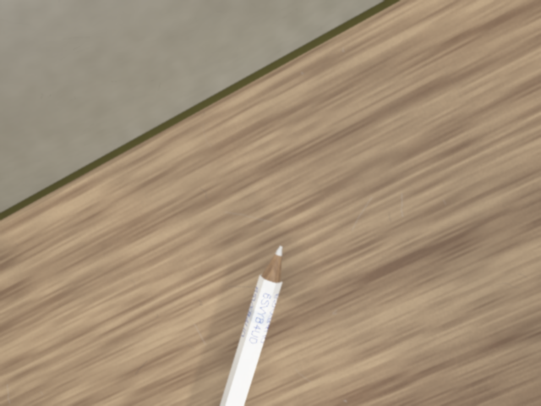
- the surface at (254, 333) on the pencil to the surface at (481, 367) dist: 8.2 cm
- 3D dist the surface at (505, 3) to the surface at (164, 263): 14.6 cm
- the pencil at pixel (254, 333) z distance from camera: 15.3 cm
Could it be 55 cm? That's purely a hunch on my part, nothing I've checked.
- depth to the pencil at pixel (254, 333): 15.3 cm
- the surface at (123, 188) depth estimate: 16 cm
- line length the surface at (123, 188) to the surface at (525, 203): 14.1 cm
